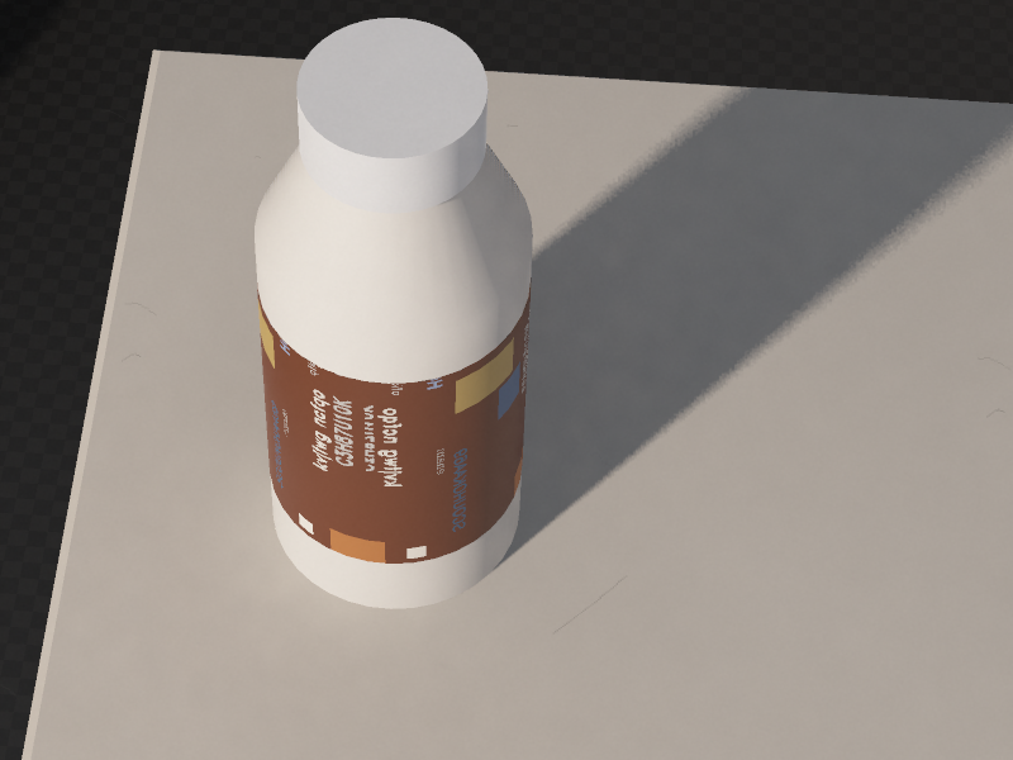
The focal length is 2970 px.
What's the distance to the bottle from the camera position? ~0.478 meters
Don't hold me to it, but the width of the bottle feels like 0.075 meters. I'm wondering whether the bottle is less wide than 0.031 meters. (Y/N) N
